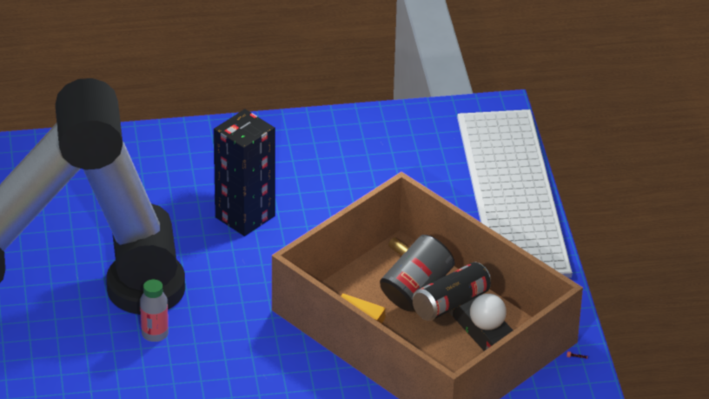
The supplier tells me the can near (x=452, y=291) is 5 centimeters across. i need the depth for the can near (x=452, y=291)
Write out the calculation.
Physical size = 5.0 cm, as given
Endpoints: (444, 276), (459, 305)
Size in the image = √((459 − 444)² + (305 − 276)²) = 33 px
Focal length ≈ 2770 px
Depth = focal length × physical size ÷ size in the image = 2770 × 5.0 ÷ 33 = 419.7 cm
